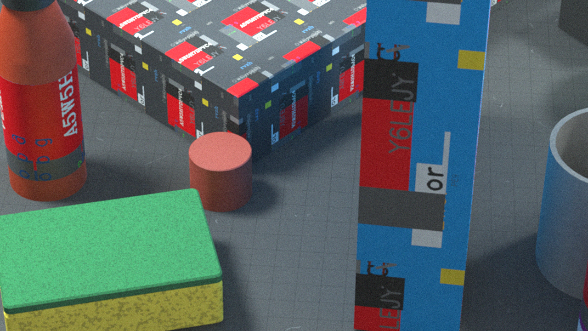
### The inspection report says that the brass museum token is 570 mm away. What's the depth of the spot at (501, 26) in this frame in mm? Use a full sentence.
The z-distance from the camera to the spot at (501, 26) is 1098 mm.

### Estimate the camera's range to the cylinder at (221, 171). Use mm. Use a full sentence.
Along the camera's viewing axis, the cylinder at (221, 171) is 933 mm out.

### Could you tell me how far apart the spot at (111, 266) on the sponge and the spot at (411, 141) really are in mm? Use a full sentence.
As the crow flies, the spot at (111, 266) on the sponge to the spot at (411, 141) is 175 mm.

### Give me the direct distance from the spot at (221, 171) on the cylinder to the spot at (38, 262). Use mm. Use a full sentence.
The distance from the spot at (221, 171) on the cylinder to the spot at (38, 262) is 121 mm.

